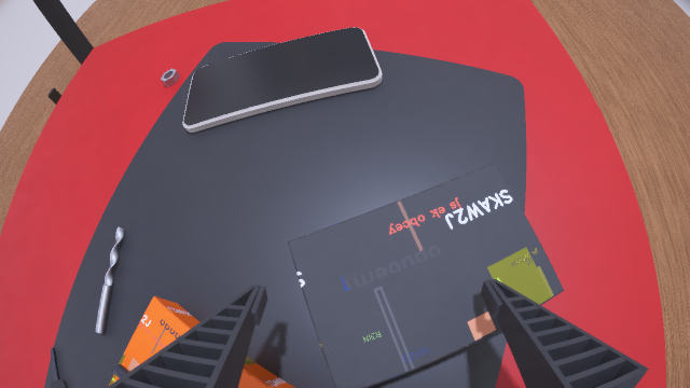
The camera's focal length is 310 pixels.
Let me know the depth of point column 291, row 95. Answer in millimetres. 213
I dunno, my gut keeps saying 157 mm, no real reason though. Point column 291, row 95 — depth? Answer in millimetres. 213
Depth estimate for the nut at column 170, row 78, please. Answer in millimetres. 254
